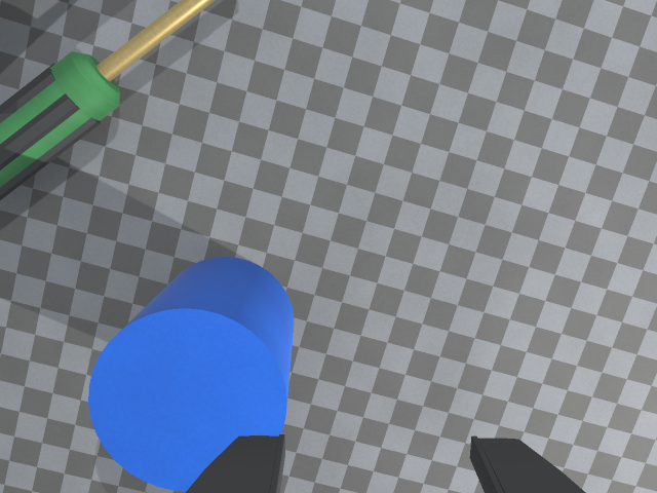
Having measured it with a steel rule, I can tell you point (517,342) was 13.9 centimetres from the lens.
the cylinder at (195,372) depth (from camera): 9.1 centimetres
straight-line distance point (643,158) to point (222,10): 10.8 centimetres
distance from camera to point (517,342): 13.9 centimetres
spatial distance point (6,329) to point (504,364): 12.8 centimetres
